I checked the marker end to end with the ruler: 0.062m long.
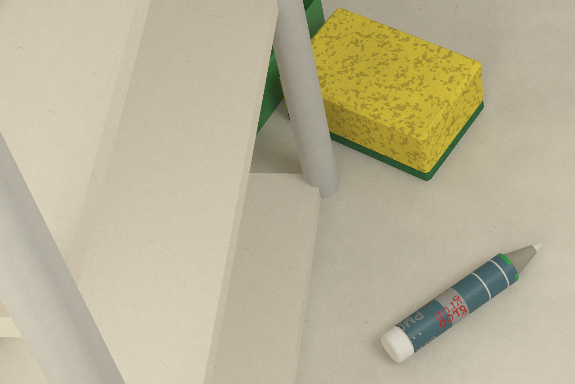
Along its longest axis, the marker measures 0.062m.
